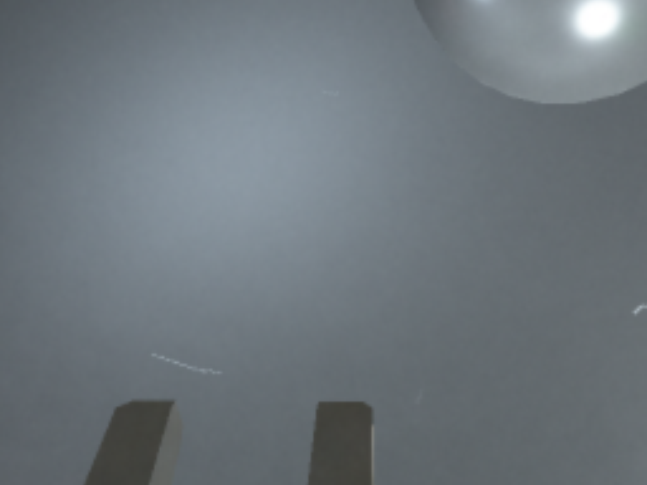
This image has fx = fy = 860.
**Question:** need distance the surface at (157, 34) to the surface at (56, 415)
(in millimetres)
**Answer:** 190 mm

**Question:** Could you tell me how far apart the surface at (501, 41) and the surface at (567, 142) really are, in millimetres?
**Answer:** 75 mm

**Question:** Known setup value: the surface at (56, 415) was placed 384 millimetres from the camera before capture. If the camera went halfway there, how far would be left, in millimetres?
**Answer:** 192 mm

